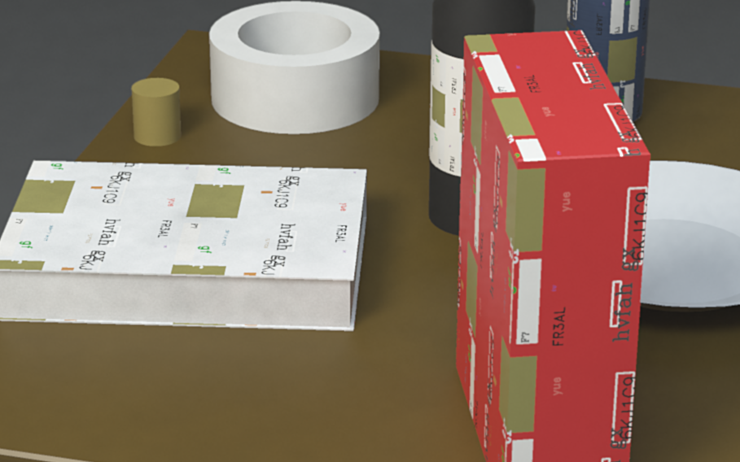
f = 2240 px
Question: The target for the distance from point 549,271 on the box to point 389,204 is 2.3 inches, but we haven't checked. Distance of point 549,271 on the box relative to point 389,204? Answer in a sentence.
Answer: That's roughly 14.5 inches.

